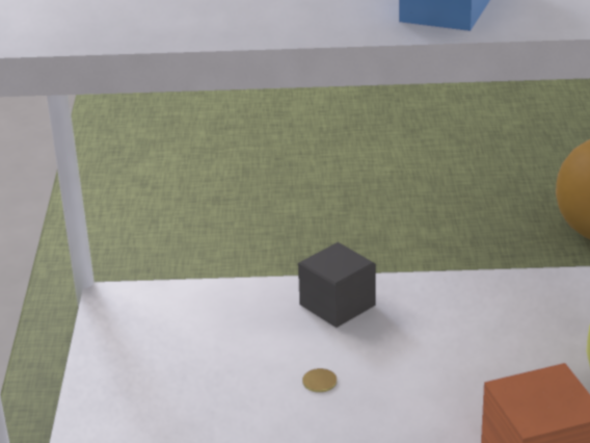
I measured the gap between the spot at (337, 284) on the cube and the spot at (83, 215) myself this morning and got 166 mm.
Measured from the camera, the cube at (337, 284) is 808 mm away.
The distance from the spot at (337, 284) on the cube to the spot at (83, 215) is 166 mm.
